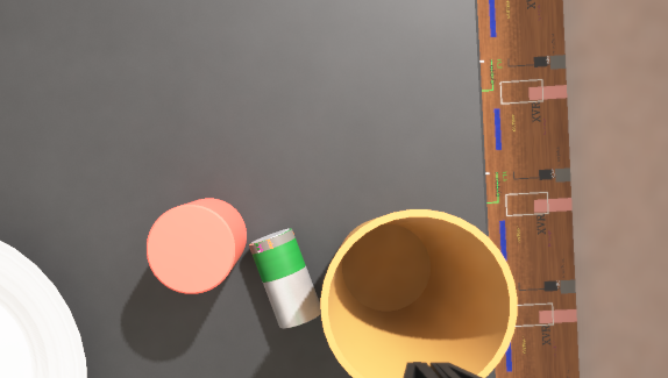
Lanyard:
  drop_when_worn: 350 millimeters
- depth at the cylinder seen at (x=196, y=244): 302 millimeters
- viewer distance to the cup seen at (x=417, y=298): 369 millimeters
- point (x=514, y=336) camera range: 1153 millimeters
